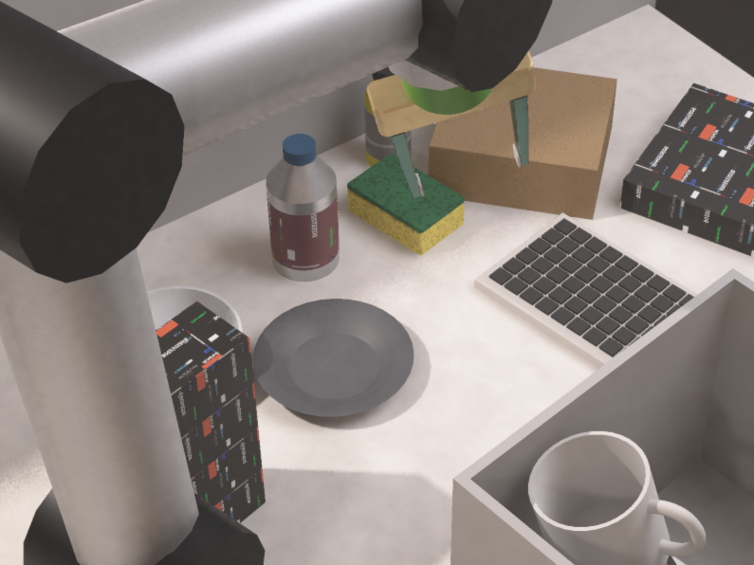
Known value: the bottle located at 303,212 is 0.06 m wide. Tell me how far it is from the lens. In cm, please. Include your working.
Real size ~ 6.0 cm (as stated)
Endpoints: (268, 209), (337, 205)
Apparent size = sqrt((337 - 268)**2 + (209 - 205)**2) = 69 px
Focal length ~ 1630 px
Depth = focal length * real size / apparent size = 1630 * 6.0 / 69 = 141.7 cm
